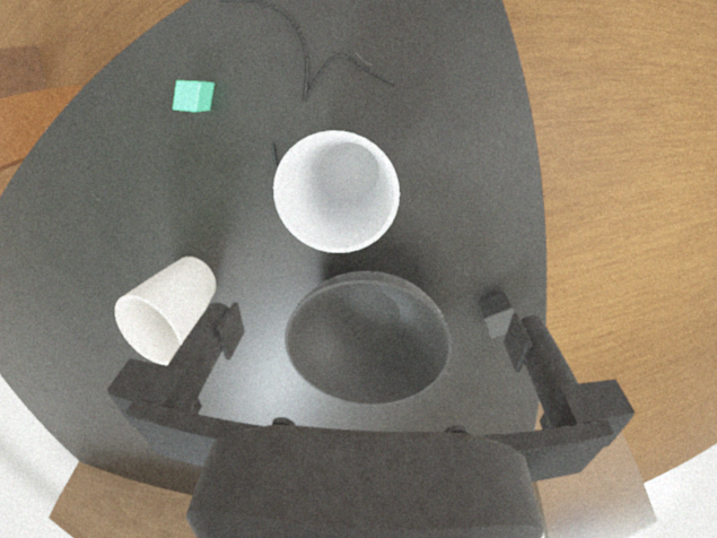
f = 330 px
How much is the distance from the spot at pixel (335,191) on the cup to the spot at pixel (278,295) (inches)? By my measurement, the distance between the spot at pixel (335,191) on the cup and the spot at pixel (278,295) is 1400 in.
It looks closer to 5.6 in, so I'd double-check that 1400 in.
